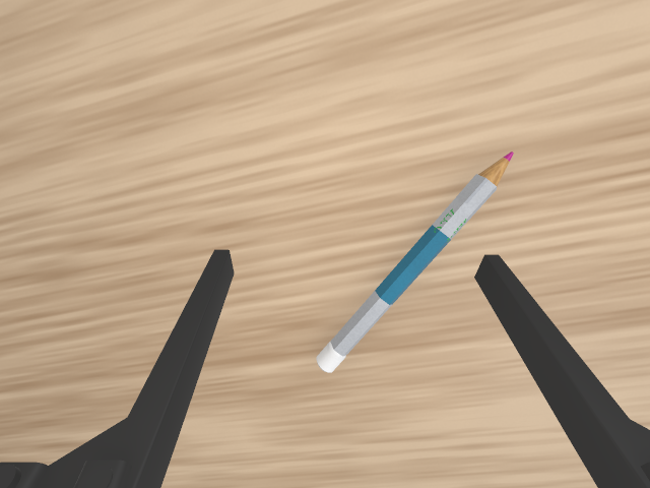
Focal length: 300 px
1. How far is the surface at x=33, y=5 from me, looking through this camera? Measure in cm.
11.5
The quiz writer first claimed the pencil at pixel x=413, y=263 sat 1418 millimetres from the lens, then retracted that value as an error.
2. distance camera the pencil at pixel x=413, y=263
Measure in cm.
11.3
